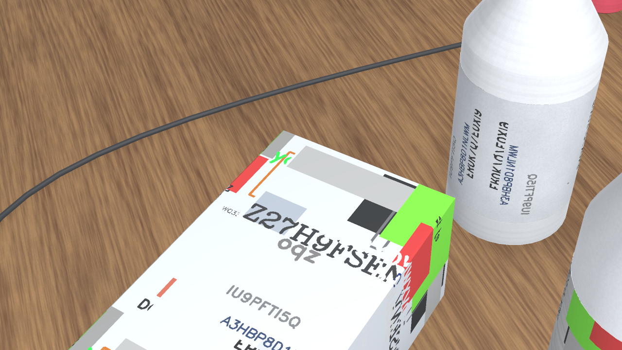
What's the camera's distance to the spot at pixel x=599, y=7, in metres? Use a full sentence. The distance between the lens and the spot at pixel x=599, y=7 is 0.545 metres.
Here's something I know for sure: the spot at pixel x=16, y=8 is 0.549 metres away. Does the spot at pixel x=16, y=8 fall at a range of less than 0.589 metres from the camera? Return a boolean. True
